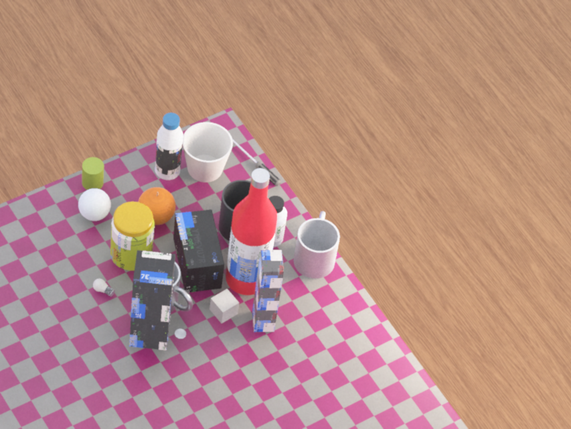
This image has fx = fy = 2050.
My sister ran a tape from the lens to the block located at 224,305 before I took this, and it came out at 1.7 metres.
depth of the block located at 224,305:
1.7 metres
